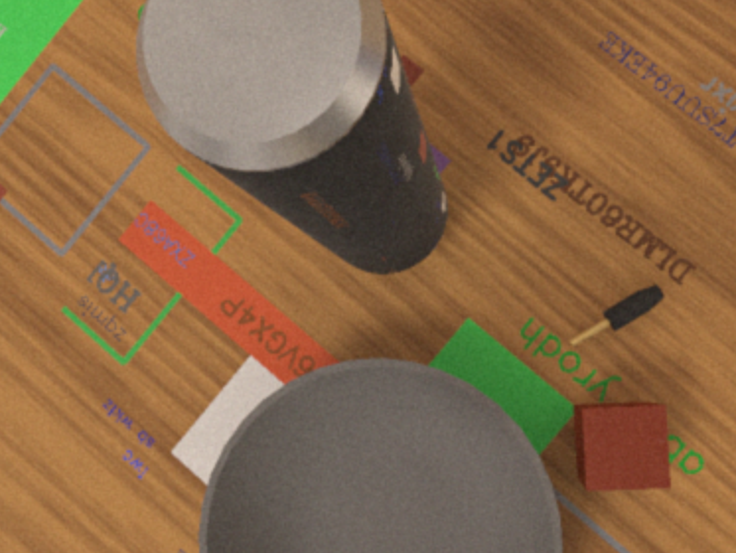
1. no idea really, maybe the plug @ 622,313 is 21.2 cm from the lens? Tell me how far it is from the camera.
22.1 cm
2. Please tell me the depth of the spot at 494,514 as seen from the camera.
22.2 cm
